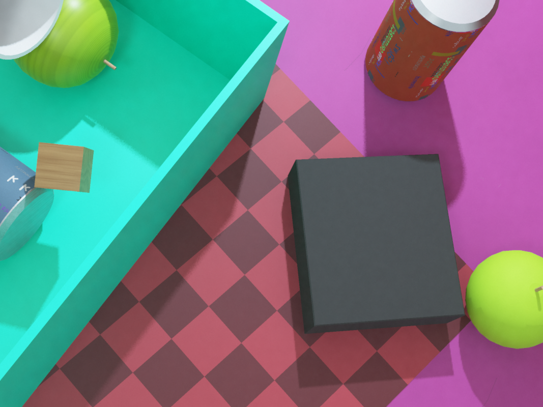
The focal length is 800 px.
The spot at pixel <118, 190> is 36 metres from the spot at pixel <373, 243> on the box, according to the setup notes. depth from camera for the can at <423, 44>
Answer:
Depth: 0.57 metres.
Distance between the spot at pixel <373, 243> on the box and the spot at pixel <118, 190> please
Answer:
About 0.192 metres, going by the photo. Is 36 metres a typo?
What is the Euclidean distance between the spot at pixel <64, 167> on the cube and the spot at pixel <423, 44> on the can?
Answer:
roughly 0.263 metres
